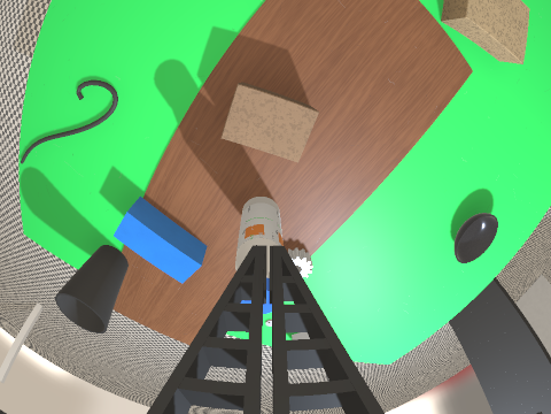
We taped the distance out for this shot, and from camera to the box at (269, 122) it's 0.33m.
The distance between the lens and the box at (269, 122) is 0.33m.
